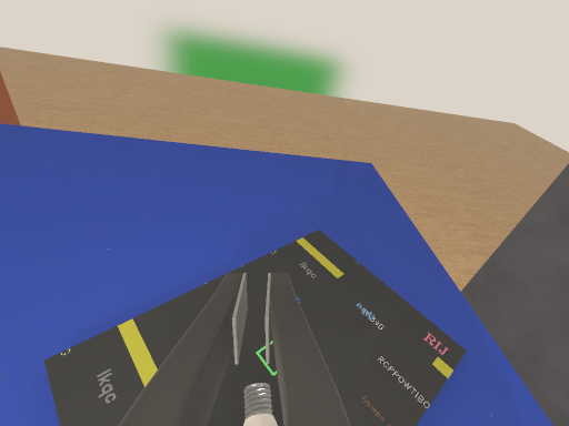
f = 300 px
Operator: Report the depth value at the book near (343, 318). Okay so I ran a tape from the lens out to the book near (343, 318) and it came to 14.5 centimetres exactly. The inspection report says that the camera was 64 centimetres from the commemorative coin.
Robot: 14.5 centimetres.
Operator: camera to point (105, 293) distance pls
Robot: About 14.3 centimetres.
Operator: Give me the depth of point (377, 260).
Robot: About 19.5 centimetres.
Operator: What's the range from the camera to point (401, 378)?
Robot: About 12.6 centimetres.
